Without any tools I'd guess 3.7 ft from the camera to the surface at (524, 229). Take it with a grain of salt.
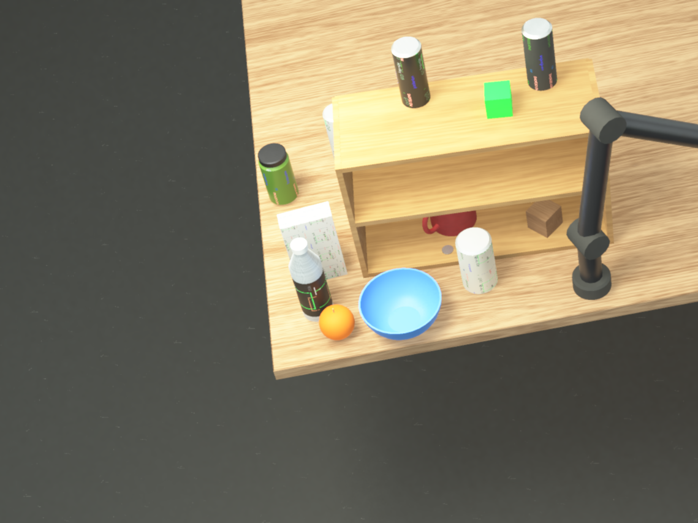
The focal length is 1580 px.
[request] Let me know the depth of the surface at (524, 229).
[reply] About 9.9 ft from the camera.
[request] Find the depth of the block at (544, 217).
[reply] Roughly 9.7 ft from the viewpoint.
